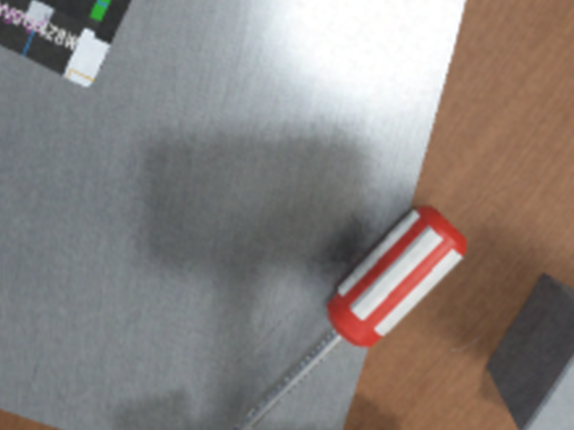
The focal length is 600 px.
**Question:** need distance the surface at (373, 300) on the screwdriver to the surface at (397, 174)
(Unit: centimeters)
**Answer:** They're about 4.5 centimetres apart.

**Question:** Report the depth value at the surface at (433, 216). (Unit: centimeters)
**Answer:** Its depth is about 19 centimetres.

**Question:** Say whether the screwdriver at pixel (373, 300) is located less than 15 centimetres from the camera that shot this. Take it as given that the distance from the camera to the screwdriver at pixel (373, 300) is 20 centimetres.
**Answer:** Nope

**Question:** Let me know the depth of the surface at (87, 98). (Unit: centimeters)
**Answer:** 21.7 centimetres.

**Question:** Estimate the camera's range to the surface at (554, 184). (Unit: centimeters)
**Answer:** The depth is 21.2 centimetres.

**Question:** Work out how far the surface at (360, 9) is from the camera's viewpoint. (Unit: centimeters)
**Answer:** 20.3 centimetres from the camera.

